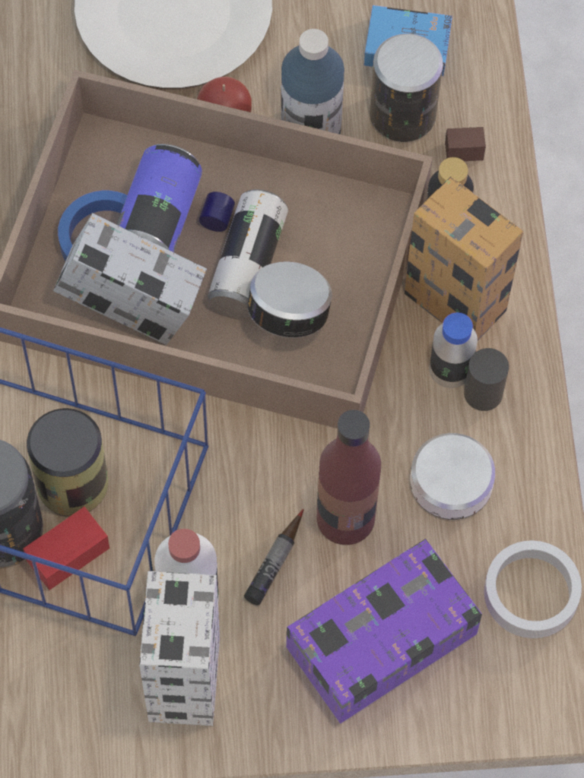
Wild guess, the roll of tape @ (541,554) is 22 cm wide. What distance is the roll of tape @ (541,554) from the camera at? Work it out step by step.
Actual size ~ 9.4 cm
Endpoints: (486, 576), (578, 602)
Size in pixels = sqrt((578 - 486)**2 + (602 - 576)**2) = 96 px
Focal length ~ 2240 px
Distance from the camera = focal length * actual size / size in pixels = 2240 * 9.4 / 96 = 219.3 cm
